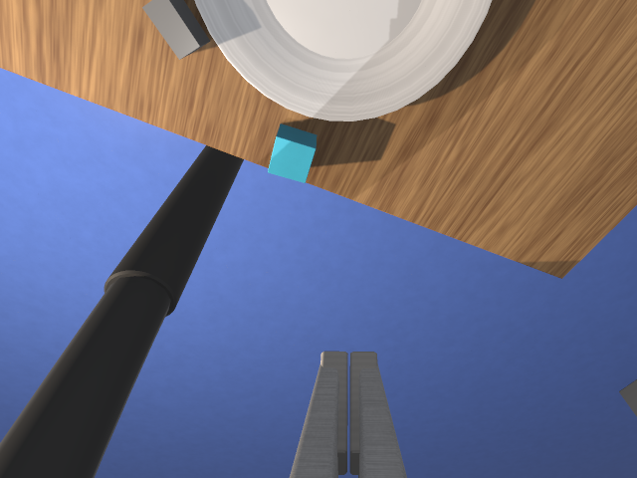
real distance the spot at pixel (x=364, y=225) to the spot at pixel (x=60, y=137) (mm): 1076
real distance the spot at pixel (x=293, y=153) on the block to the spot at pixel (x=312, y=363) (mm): 1742
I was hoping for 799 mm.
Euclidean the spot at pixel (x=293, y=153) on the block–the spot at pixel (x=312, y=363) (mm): 1742
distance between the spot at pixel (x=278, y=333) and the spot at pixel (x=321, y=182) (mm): 1486
